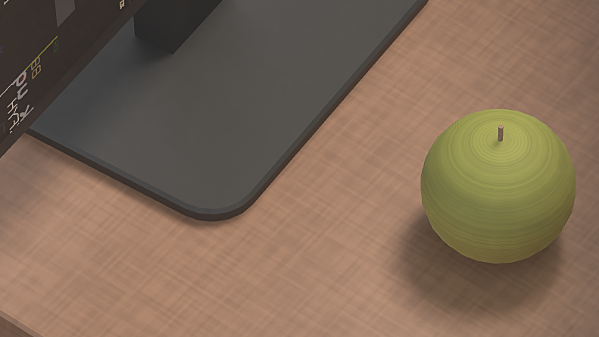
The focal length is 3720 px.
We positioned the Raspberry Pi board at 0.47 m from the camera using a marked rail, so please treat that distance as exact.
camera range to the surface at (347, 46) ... 2 m
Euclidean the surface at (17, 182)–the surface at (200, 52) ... 0.13 m
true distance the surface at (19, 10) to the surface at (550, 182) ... 0.28 m
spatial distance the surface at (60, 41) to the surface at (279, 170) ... 0.16 m
